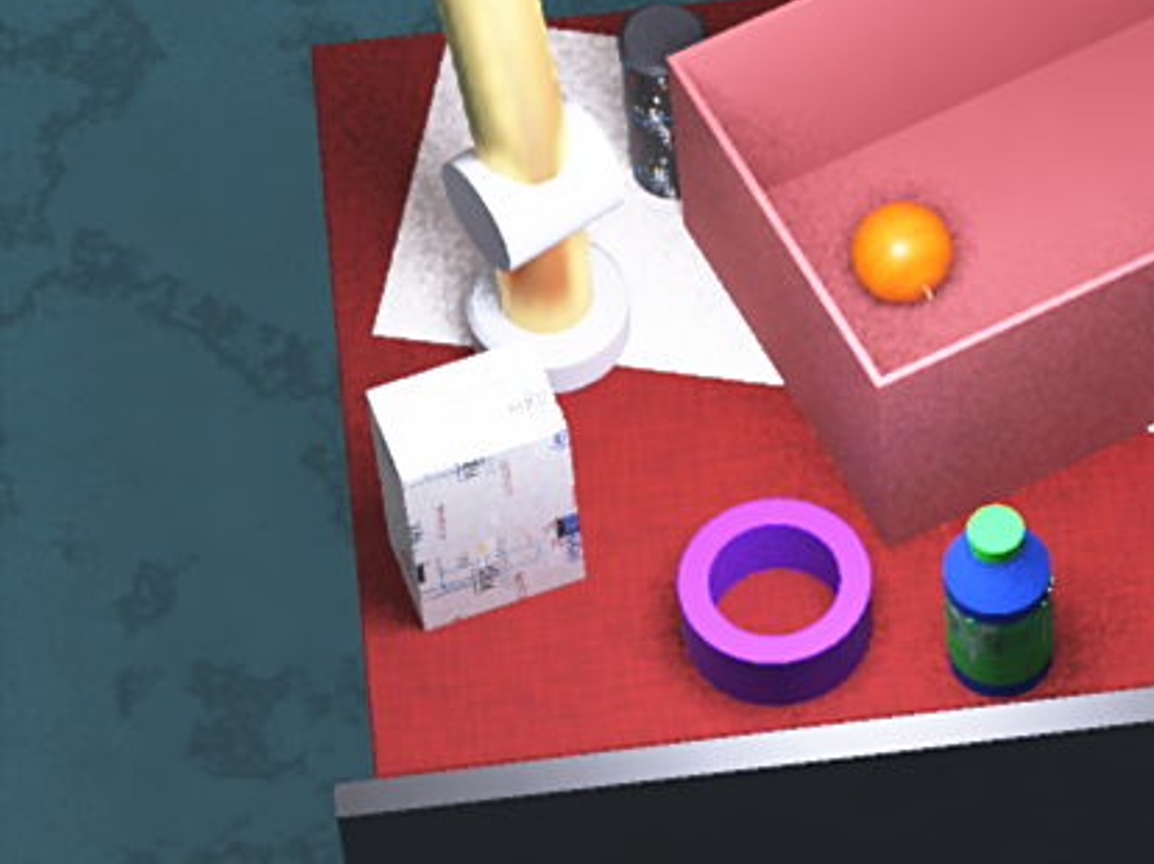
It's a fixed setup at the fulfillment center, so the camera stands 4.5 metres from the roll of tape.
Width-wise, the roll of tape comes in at 0.11 metres.
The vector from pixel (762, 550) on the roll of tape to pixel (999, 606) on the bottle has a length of 0.18 metres.
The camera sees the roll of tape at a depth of 4.5 metres.
